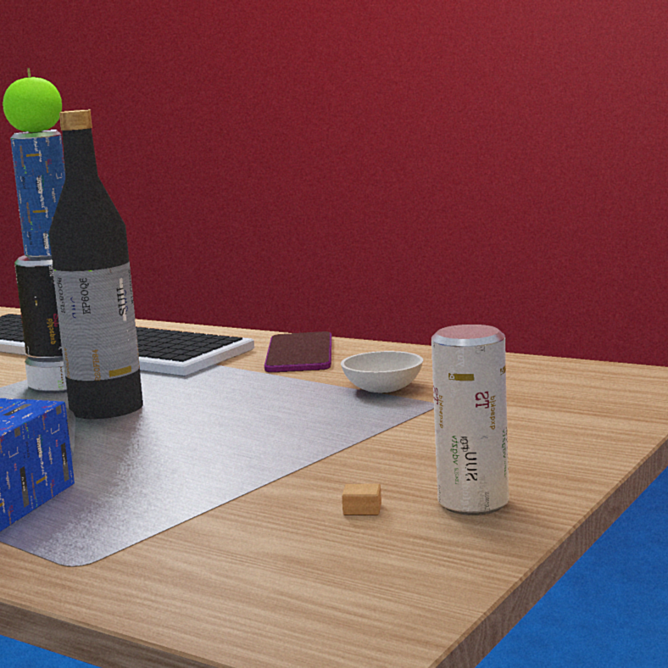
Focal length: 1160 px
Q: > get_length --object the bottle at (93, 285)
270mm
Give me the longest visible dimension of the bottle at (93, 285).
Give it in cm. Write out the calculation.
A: Physical size = 27.0 cm, as given
Answer: 27.0 cm
